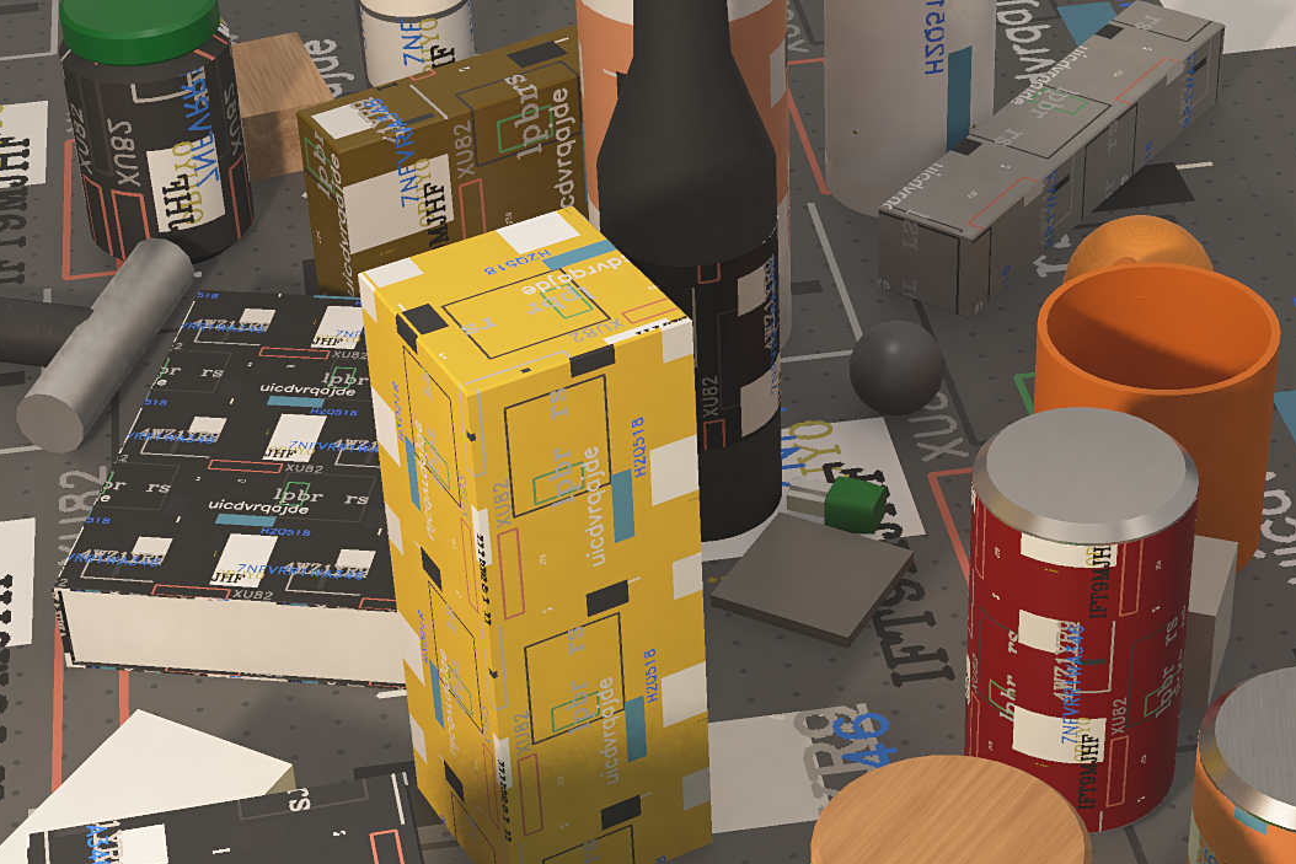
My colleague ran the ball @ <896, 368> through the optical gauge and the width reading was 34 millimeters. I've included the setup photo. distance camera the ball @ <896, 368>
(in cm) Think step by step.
Actual size ≈ 3.4 cm (your figure)
Endpoints: (850, 368), (943, 368)
Apparent size = 943 - 850 = 93 px
Focal length ≈ 3010 px
Depth = focal length × actual size / apparent size = 3010 × 3.4 / 93 = 110.0 cm
